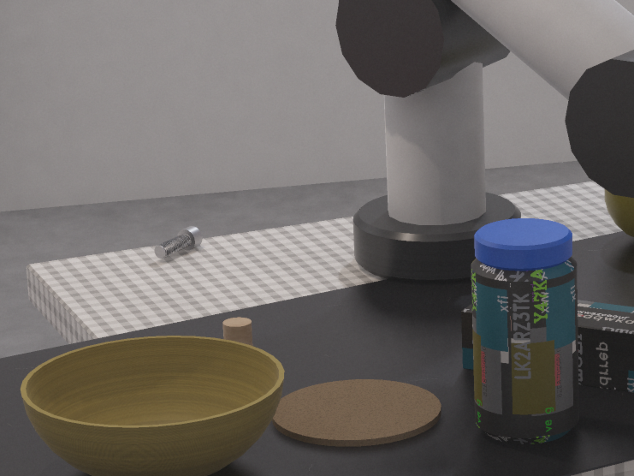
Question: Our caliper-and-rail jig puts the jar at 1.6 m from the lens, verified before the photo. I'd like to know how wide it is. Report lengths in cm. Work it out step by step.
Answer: Depth ≈ 160.0 cm (given)
Opposite edges: (472, 332), (577, 330)
Span in pixels = √((577 − 472)² + (332 − 330)²) = 105 px
Focal length ≈ 2830 px
Real span = depth × span in pixels ÷ focal length = 160.0 × 105 ÷ 2830 = 5.9 cm
